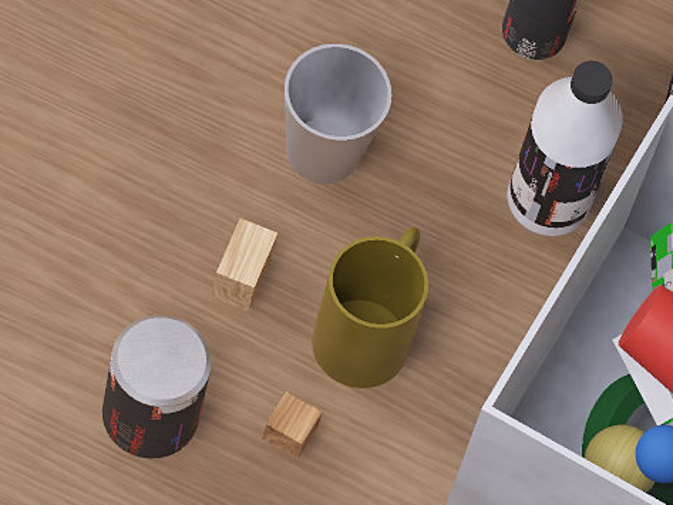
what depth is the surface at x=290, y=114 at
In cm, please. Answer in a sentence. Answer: The depth at the surface at x=290, y=114 is 346 cm.
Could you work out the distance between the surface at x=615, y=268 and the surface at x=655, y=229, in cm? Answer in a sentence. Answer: Measured in 3D, the distance from the surface at x=615, y=268 to the surface at x=655, y=229 is 4 cm.
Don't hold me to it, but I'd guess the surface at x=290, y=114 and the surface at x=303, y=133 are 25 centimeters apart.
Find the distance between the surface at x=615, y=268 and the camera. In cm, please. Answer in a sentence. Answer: Along the camera's viewing axis, the surface at x=615, y=268 is 355 cm out.
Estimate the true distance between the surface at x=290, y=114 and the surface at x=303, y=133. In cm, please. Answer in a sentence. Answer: The vector from the surface at x=290, y=114 to the surface at x=303, y=133 has a length of 2 cm.
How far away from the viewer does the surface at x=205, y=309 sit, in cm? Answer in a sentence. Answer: The surface at x=205, y=309 has a depth from the camera of 350 cm.
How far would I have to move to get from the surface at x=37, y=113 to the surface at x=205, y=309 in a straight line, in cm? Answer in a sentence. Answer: A straight line from the surface at x=37, y=113 to the surface at x=205, y=309 would be 21 cm long.
